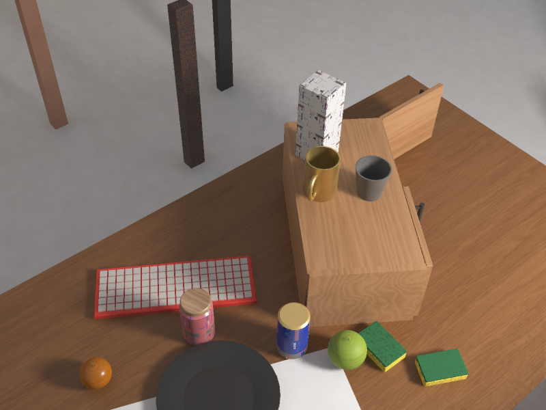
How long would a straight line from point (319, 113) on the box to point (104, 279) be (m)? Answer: 0.61
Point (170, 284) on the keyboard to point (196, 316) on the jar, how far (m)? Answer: 0.19
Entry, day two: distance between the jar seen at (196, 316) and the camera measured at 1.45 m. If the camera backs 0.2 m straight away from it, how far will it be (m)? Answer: 1.65
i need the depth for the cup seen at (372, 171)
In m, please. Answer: 1.59
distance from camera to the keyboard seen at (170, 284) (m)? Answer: 1.63
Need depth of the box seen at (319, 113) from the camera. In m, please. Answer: 1.53
